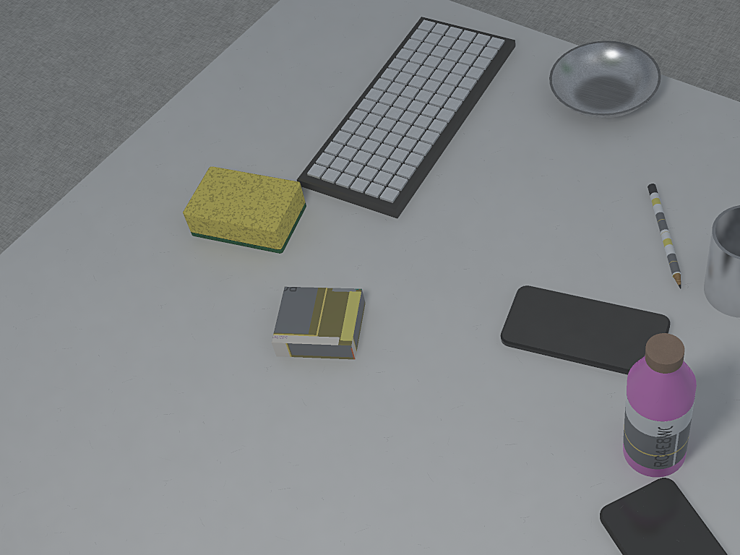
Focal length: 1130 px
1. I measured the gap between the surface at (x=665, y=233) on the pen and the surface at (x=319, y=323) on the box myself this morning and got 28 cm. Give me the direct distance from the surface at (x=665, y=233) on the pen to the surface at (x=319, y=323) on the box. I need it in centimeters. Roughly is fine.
Between the surface at (x=665, y=233) on the pen and the surface at (x=319, y=323) on the box, the distance is 28 cm.
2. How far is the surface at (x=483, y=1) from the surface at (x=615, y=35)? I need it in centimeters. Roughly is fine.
The distance from the surface at (x=483, y=1) to the surface at (x=615, y=35) is 24 cm.
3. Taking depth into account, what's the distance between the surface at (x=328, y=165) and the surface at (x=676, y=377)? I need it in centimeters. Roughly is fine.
Measured in 3D, the distance from the surface at (x=328, y=165) to the surface at (x=676, y=377) is 40 cm.
